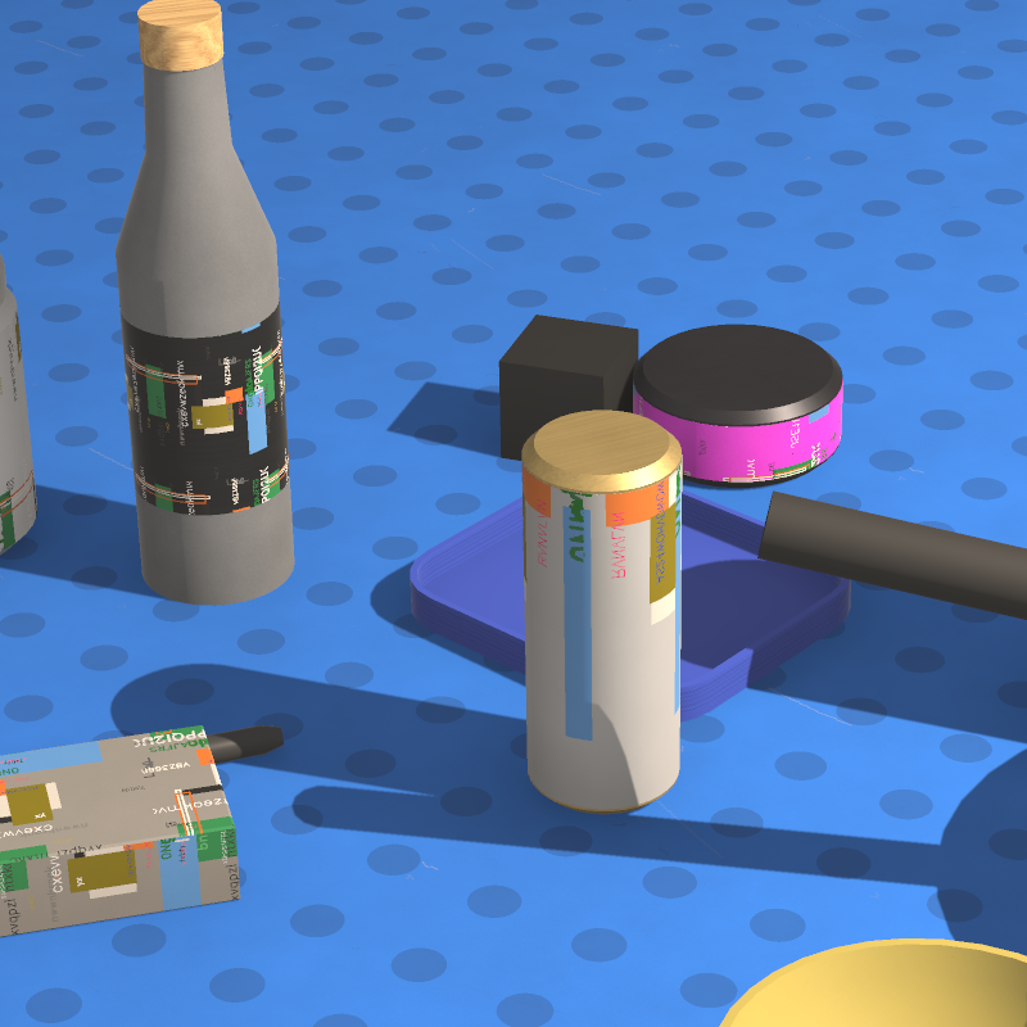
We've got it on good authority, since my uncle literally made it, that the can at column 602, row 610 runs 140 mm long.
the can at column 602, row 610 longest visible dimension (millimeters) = 140
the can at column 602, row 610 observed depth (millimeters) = 1125
